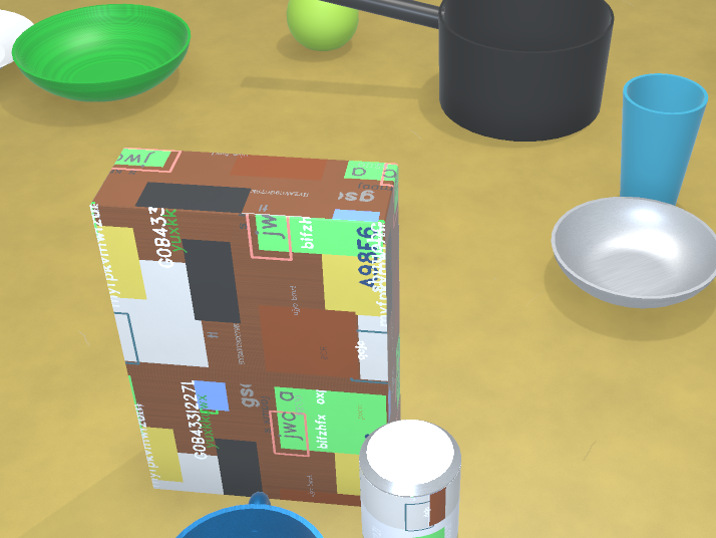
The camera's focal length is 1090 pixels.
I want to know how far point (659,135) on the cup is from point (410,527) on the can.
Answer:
46.1 cm
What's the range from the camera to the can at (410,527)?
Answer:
55.5 cm
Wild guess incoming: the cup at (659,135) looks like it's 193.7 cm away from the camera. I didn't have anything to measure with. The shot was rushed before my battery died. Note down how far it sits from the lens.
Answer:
88 cm
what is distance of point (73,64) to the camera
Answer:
118.3 cm
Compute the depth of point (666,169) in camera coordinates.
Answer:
90.3 cm
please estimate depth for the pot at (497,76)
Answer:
101 cm
